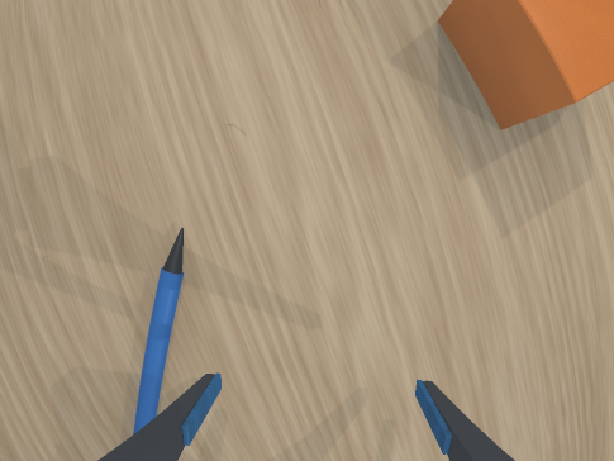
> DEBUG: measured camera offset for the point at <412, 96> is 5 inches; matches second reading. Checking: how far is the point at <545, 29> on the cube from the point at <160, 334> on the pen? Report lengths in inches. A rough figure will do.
6 inches
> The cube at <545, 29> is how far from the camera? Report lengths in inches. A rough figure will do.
3 inches
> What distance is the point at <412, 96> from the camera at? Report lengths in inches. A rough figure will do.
5 inches
